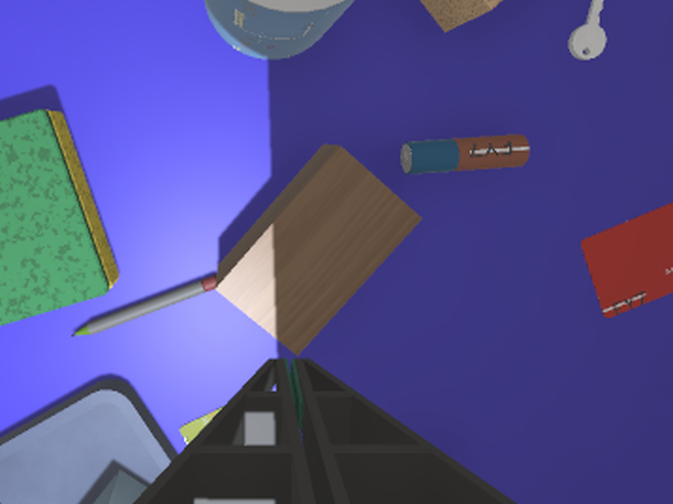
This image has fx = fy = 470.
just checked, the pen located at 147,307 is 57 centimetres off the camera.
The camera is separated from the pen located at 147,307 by 57 centimetres.
